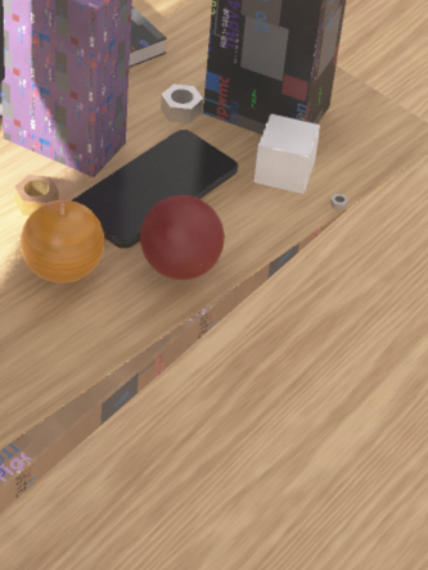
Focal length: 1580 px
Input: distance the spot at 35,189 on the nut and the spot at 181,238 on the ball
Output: Approximately 6.5 inches.
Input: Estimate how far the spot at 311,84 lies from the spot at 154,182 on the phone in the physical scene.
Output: 6.2 inches or so.
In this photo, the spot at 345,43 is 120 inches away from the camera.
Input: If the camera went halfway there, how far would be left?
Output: It works out to 60 inches.
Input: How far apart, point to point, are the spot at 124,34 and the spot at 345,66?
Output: It comes to 68.8 inches.
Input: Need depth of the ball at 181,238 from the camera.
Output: That's 48.6 inches.
